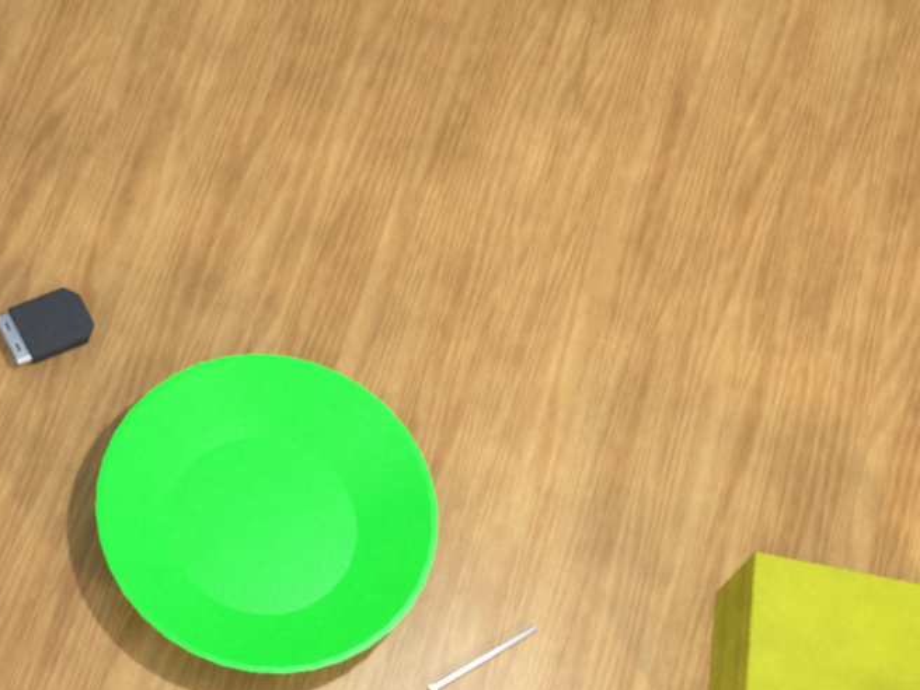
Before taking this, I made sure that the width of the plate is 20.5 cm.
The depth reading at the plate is 130.6 cm.
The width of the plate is 20.5 cm.
